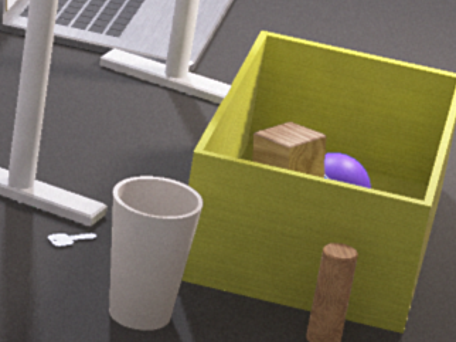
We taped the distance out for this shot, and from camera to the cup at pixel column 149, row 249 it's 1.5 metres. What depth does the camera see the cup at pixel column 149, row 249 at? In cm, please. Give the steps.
Depth = 150.0 cm (your figure)
So the depth is 150.0 cm.
